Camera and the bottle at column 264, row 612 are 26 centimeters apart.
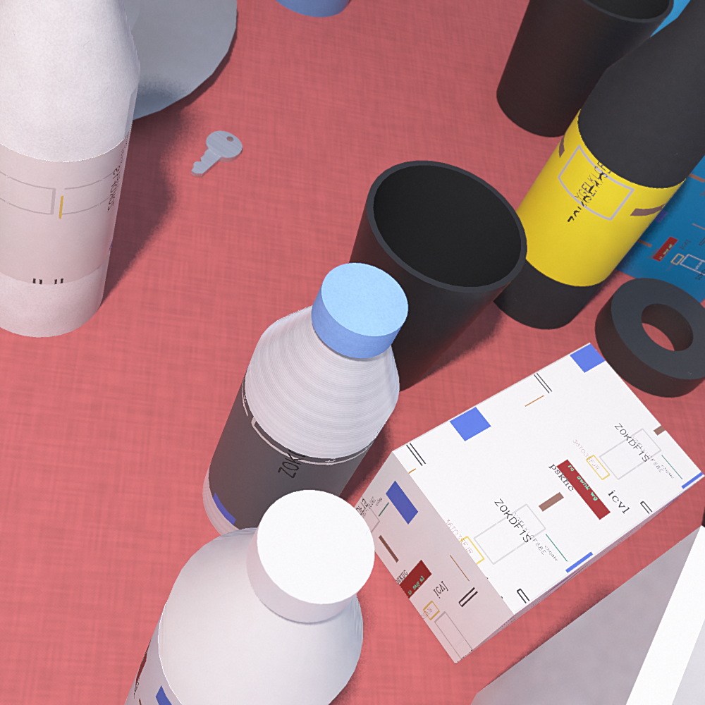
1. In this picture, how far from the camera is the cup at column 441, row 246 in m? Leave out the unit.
0.494
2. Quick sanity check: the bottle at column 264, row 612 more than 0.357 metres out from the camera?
No
